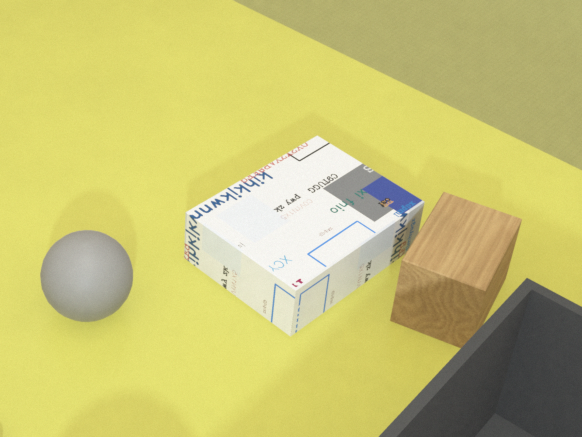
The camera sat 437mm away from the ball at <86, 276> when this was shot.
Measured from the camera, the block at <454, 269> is 450mm away.
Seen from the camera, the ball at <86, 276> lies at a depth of 437mm.
